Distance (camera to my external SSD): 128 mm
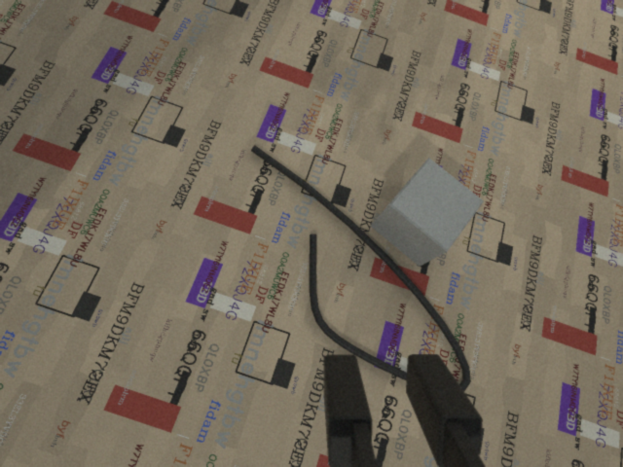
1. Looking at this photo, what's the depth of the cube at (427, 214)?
298 mm.
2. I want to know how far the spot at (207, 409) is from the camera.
290 mm.
